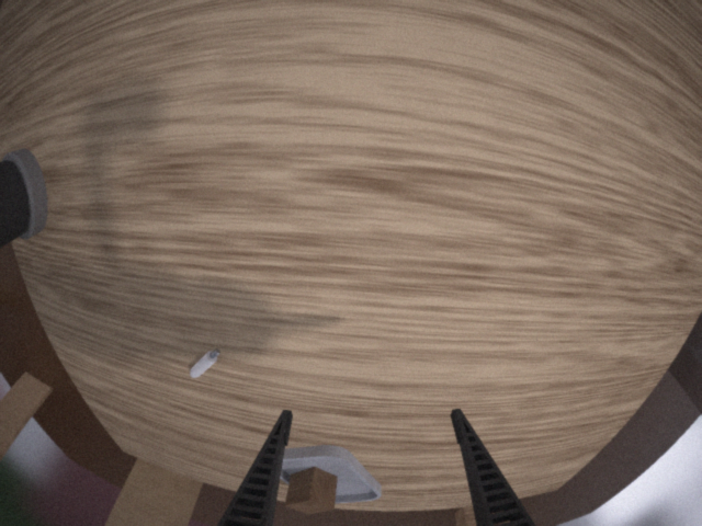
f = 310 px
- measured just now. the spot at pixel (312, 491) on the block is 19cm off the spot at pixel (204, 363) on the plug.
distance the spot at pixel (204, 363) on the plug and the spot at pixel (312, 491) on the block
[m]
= 0.19
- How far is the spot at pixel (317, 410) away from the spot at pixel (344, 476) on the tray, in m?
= 0.138
